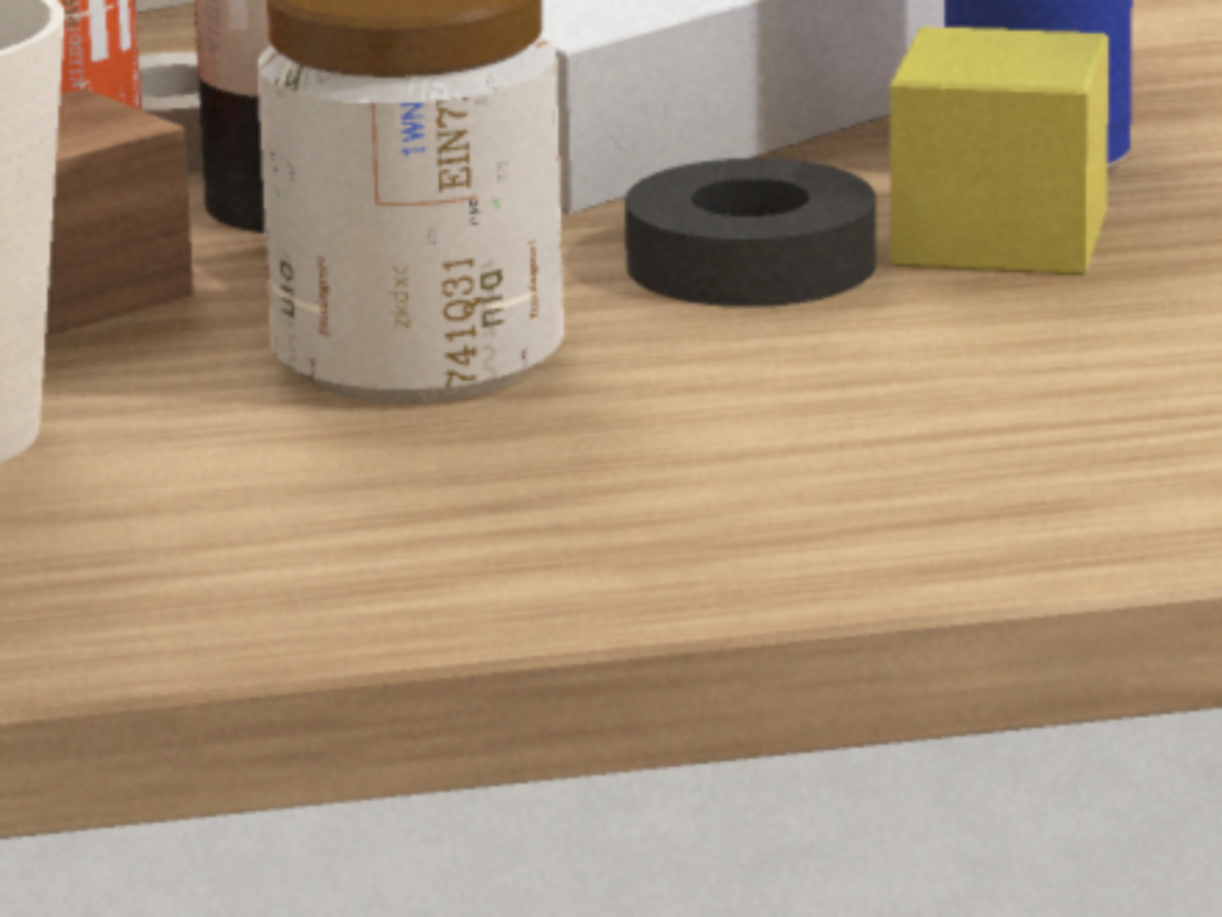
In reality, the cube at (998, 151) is 6 cm wide.
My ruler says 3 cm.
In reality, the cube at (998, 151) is 3 cm wide.
